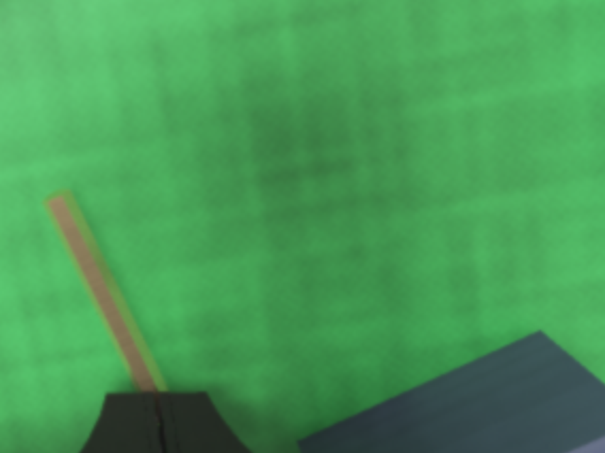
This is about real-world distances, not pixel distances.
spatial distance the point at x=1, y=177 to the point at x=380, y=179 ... 6.8 cm
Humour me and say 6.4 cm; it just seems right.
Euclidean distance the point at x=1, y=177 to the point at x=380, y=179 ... 6.8 cm
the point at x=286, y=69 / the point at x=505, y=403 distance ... 6.8 cm
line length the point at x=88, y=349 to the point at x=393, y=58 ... 7.6 cm
